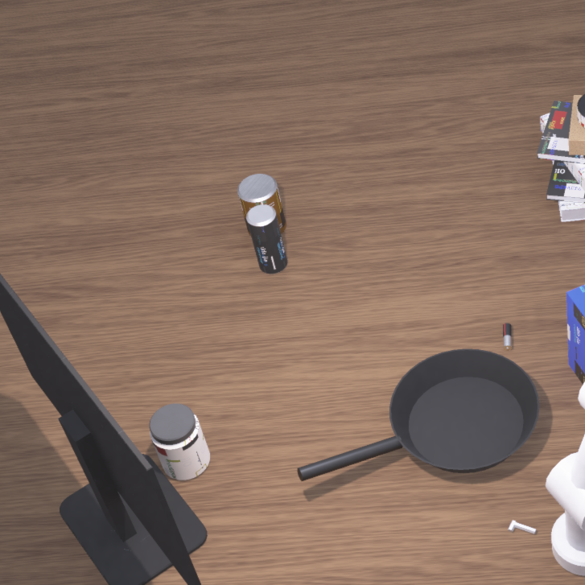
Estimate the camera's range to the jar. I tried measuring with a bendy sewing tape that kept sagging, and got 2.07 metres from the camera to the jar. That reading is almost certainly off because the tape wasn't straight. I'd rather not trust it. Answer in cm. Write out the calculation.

Physical size ~ 7.7 cm
Edge pixels: (156, 450), (202, 433)
Size in the image = sqrt((202 - 156)**2 + (450 - 433)**2) = 49 px
Focal length ~ 1390 px
Depth = focal length * physical size / size in the image = 1390 * 7.7 / 49 = 218.4 cm
